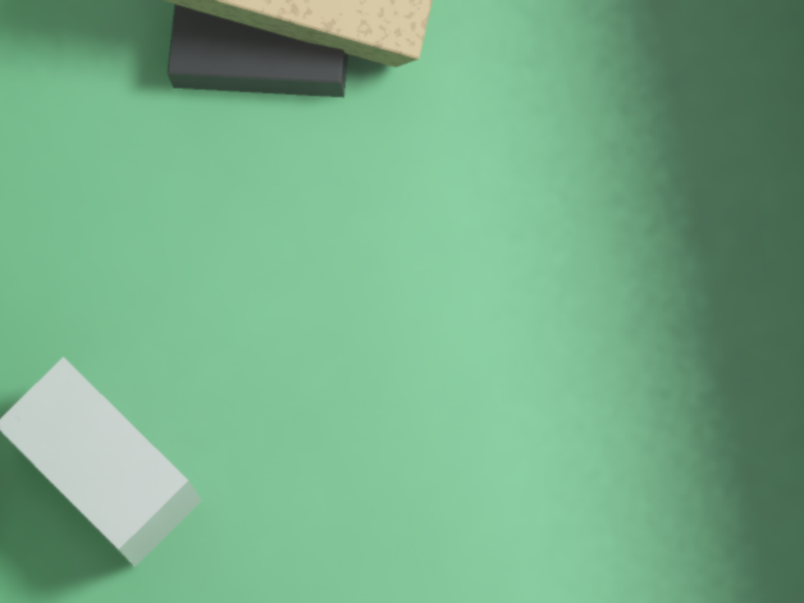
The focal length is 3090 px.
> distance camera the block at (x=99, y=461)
I'd estimate 1.23 metres.
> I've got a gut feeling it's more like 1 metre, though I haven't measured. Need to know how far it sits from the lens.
1.23 metres from the camera.
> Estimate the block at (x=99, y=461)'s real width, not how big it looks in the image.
The block at (x=99, y=461): about 0.04 metres.
